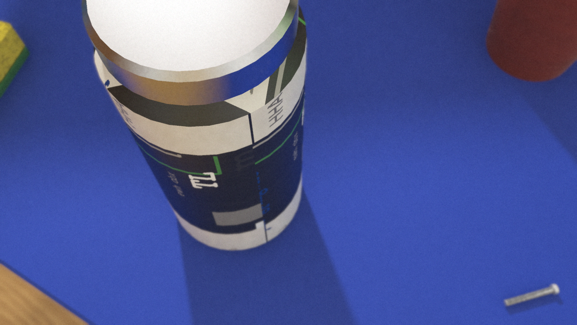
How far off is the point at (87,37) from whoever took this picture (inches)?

12.7 inches

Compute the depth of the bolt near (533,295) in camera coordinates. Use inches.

9.8 inches

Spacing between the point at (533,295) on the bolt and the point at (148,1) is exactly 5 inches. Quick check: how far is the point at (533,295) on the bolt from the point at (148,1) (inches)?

5 inches

